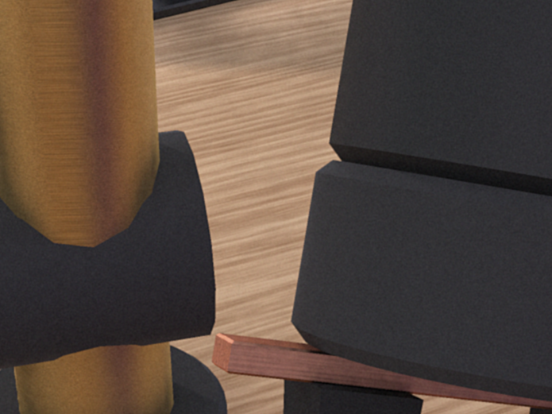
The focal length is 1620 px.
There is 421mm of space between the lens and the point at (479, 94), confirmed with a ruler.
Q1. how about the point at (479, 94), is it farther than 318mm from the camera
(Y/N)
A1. Y.

